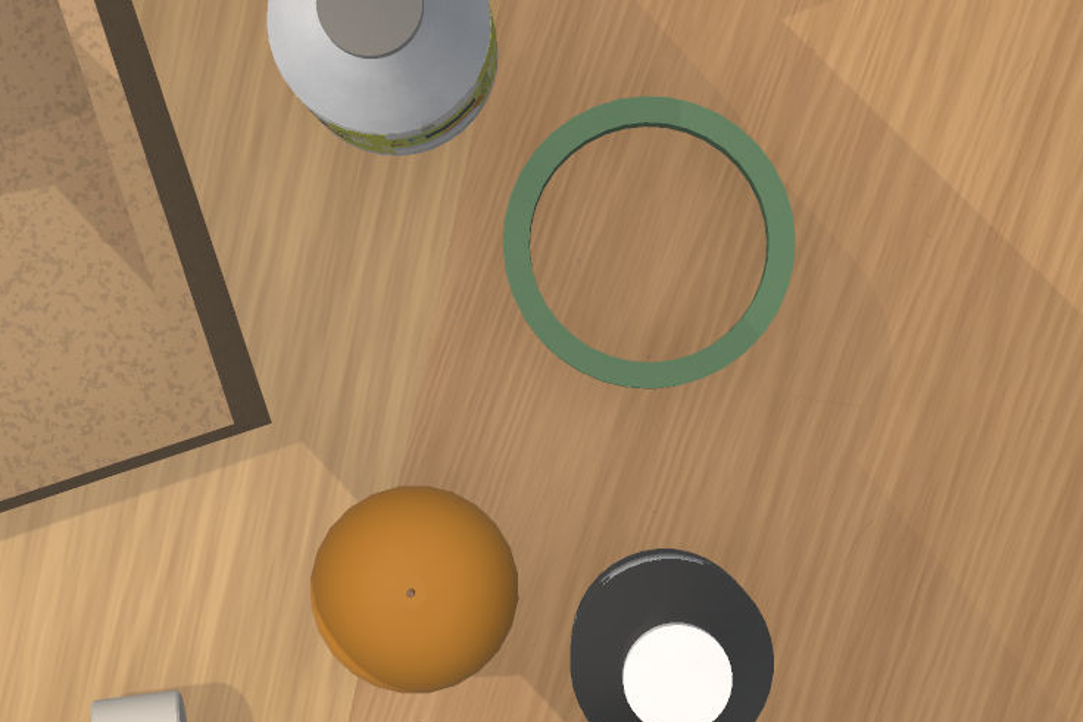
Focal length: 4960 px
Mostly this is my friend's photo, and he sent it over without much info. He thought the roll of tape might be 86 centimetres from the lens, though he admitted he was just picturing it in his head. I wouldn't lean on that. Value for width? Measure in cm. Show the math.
Depth ≈ 156.9 cm
Opposite edges: (518, 307), (779, 176)
Apparent span = √((779 − 518)² + (307 − 176)²) = 292 px
Real span = depth × apparent span ÷ focal length = 156.9 × 292 ÷ 4960 = 9.2 cm
